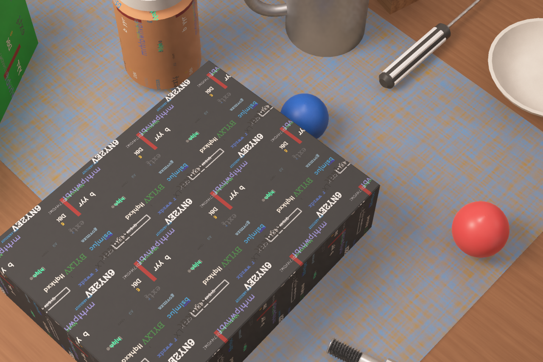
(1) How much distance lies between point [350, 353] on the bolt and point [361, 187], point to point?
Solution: 11.1 cm
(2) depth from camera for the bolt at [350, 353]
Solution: 63.2 cm
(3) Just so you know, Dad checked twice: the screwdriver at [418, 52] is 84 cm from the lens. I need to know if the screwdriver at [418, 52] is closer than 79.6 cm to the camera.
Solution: no
